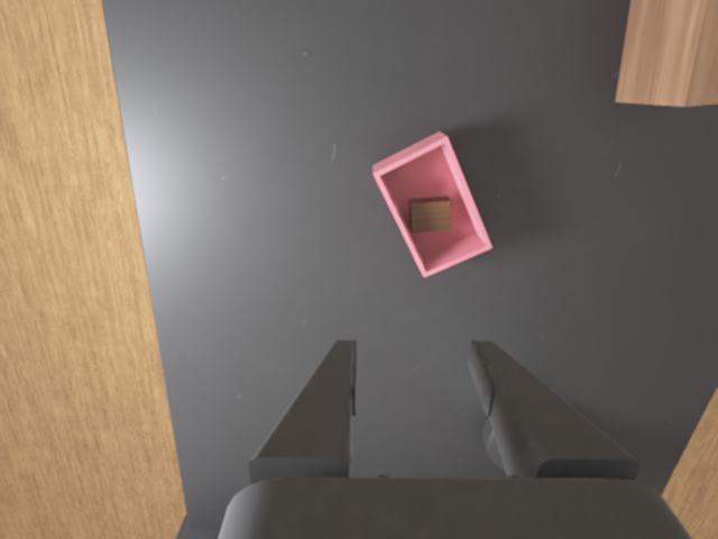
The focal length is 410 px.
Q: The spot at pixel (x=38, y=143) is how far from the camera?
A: 1.19 metres.
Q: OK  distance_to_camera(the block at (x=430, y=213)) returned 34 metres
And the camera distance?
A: About 0.317 metres, going by the photo. Is 34 metres a typo?
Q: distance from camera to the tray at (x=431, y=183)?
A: 0.323 metres.
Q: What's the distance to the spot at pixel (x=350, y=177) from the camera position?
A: 0.326 metres.
